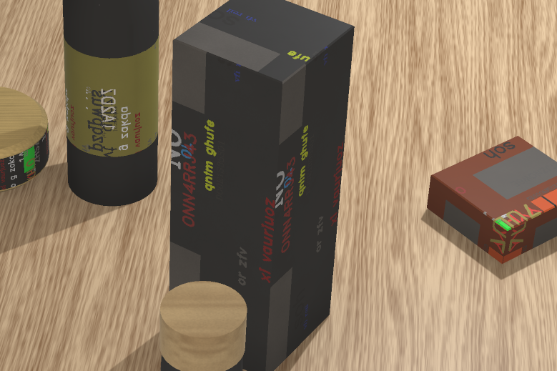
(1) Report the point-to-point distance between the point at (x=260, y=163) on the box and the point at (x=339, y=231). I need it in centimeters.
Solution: approximately 21.3 centimetres
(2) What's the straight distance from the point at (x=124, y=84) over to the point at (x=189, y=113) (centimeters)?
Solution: approximately 15.6 centimetres
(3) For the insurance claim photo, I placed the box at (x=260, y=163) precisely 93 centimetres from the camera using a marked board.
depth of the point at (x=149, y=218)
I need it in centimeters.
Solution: approximately 113.7 centimetres
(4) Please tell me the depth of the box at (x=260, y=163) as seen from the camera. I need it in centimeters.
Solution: 93 centimetres
